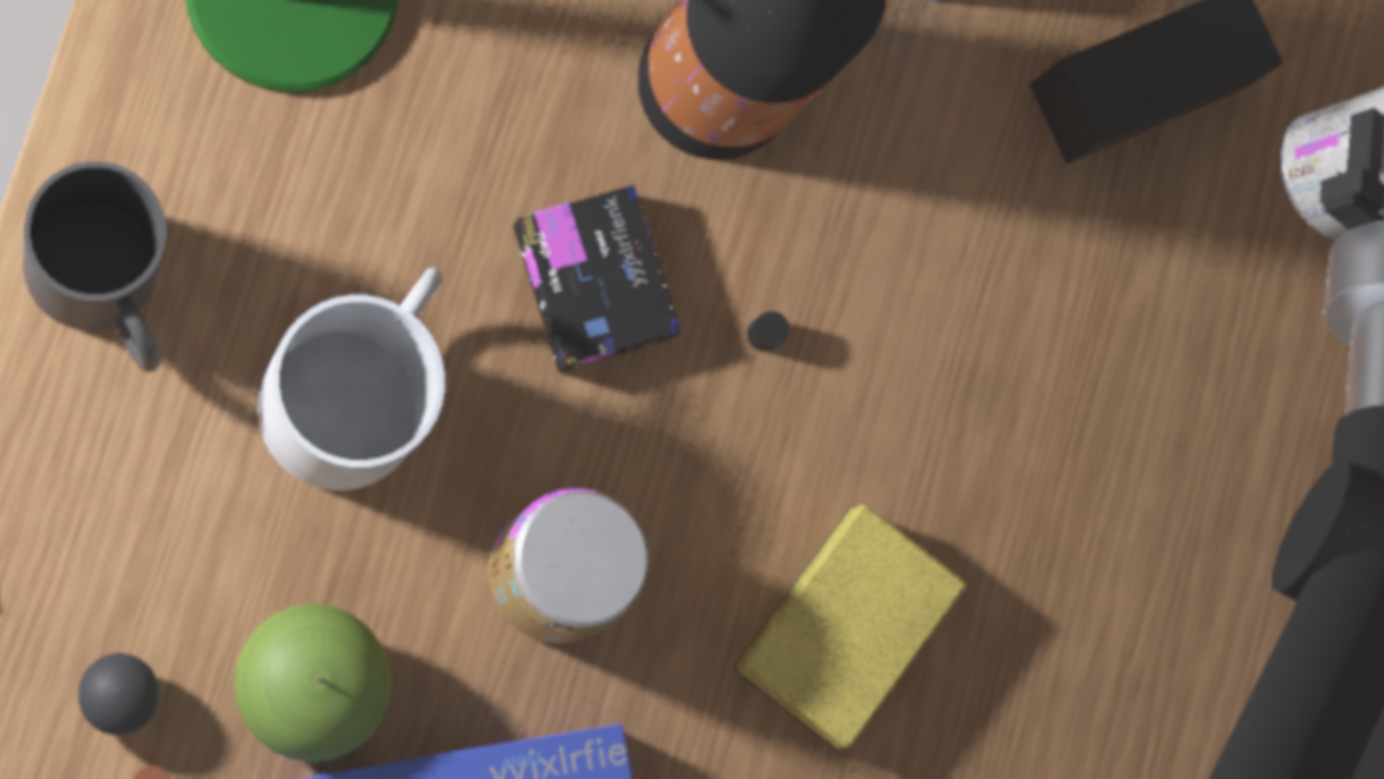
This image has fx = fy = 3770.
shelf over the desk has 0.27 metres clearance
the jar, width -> ~0.09 metres
